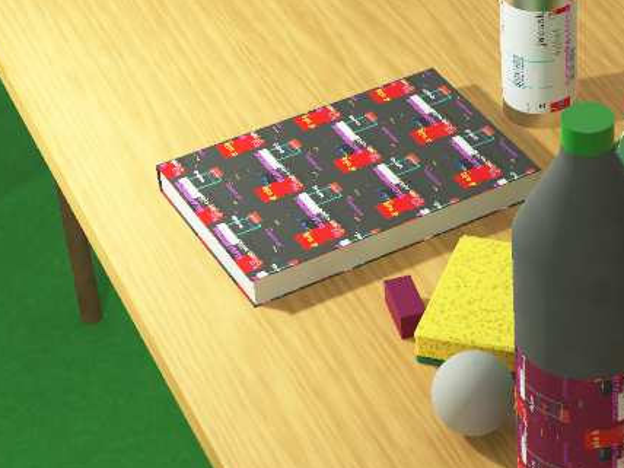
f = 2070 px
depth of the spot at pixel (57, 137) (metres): 1.7
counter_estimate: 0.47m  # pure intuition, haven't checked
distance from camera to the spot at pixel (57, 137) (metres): 1.7
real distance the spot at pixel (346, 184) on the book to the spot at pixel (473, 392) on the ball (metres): 0.28
